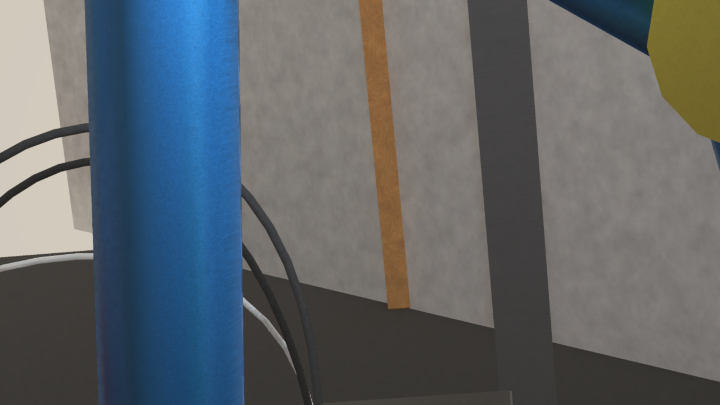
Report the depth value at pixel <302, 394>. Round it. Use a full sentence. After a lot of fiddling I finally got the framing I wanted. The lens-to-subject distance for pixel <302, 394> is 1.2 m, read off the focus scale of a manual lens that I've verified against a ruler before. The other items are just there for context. The distance from the camera to pixel <302, 394> is 1.2 m.
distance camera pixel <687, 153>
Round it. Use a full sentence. The z-distance from the camera to pixel <687, 153> is 3.51 m.
